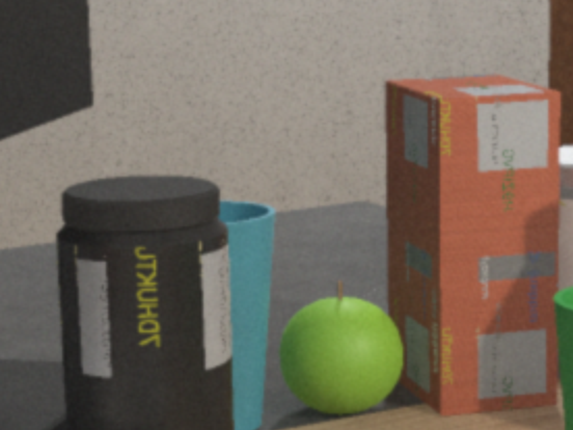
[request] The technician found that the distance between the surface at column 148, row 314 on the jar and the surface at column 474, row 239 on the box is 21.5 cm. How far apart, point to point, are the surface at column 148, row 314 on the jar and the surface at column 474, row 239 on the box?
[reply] That's given as 21.5 cm.
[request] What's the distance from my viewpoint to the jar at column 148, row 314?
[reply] 84.5 cm from the camera.
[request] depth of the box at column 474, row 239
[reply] Depth: 98.8 cm.
